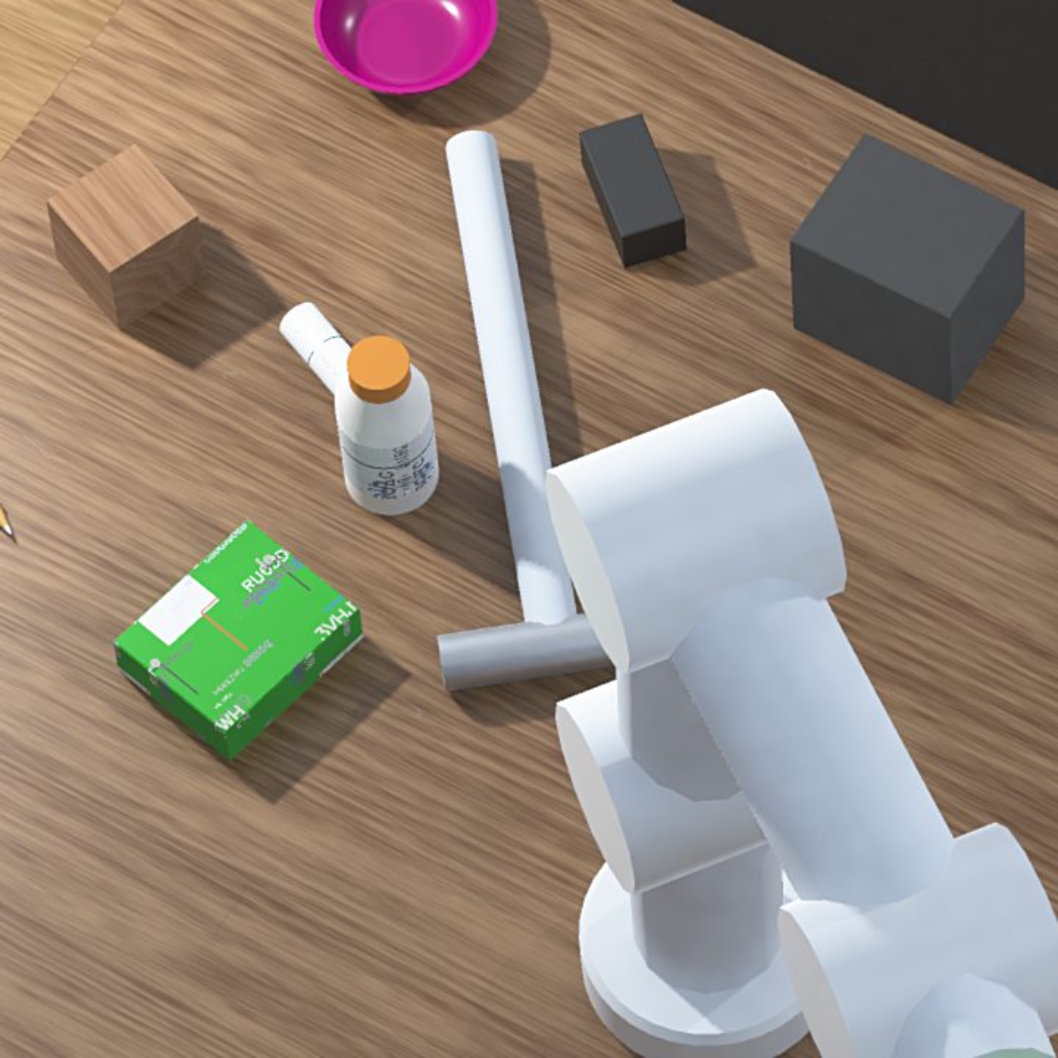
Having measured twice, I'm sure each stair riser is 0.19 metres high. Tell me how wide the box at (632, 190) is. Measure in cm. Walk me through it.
Distance ≈ 418.9 cm
Edge pixels: (598, 204), (667, 176)
Size in the image = √((667 − 598)² + (204 − 176)²) = 74 px
Focal length ≈ 8560 px
Actual size = distance × size in the image ÷ focal length = 418.9 × 74 ÷ 8560 = 3.6 cm
